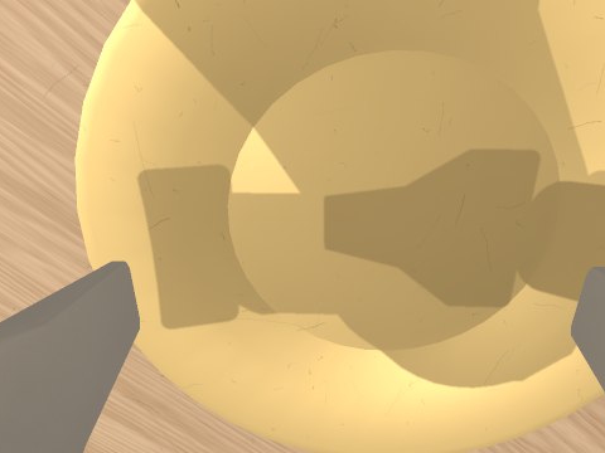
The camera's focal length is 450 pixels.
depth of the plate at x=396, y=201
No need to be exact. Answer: Approximately 0.13 m
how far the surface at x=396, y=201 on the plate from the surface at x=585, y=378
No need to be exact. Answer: Approximately 0.08 m
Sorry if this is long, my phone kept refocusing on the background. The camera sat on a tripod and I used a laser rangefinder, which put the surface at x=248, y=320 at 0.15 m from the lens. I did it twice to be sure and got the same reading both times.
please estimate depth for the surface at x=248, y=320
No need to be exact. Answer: 0.15 m
